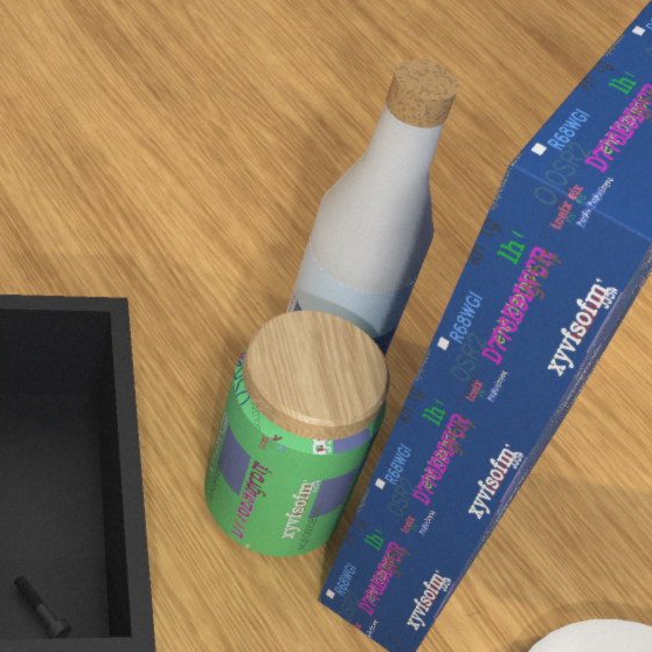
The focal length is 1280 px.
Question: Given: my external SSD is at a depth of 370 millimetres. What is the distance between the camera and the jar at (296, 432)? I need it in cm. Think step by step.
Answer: Actual size: about 7.1 cm
Edges: (224, 409), (366, 457)
Size in the image = sqrt((366 - 224)^2 + (457 - 409)^2) = 150 px
Distance from the camera = focal length * actual size / size in the image = 1280 * 7.1 / 150 = 60.6 cm
